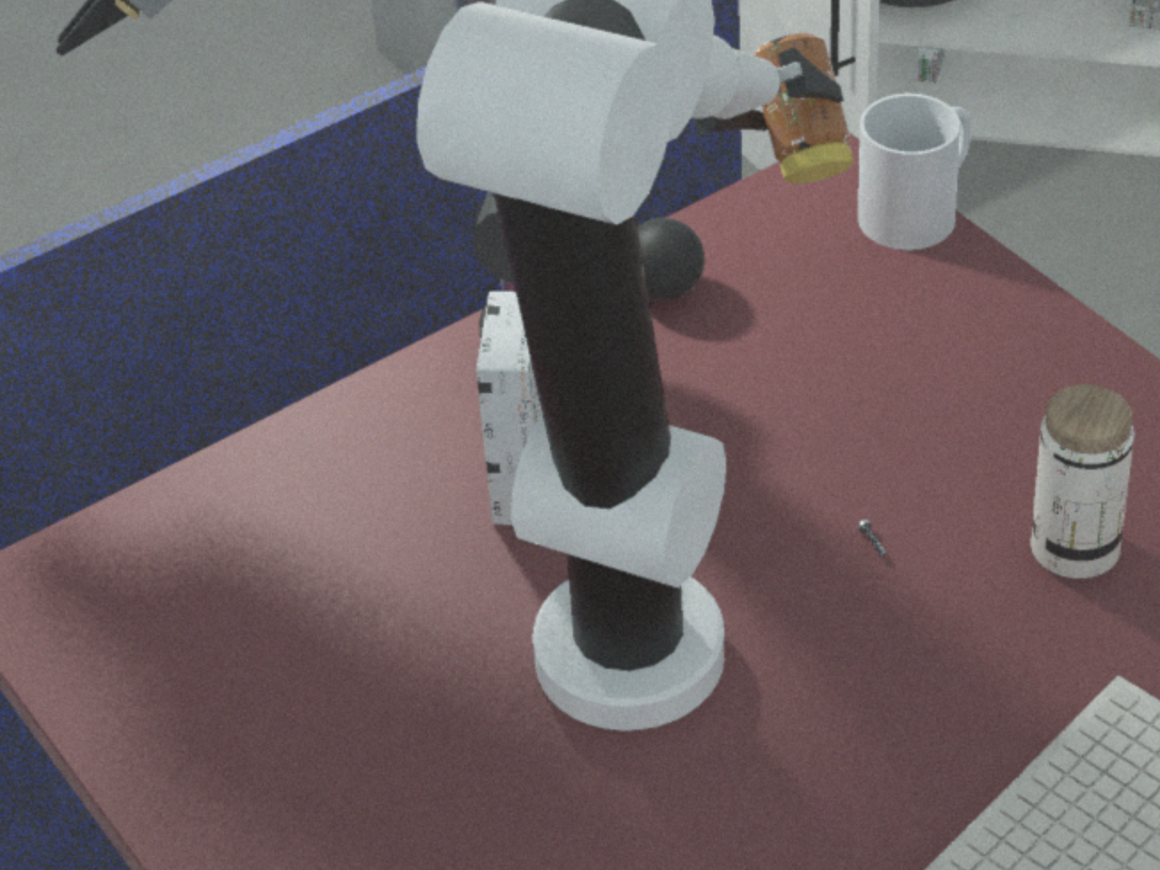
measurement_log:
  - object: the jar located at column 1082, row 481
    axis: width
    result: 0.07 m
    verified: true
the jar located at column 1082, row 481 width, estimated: 0.07 m.
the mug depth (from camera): 2.38 m.
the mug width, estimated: 0.09 m.
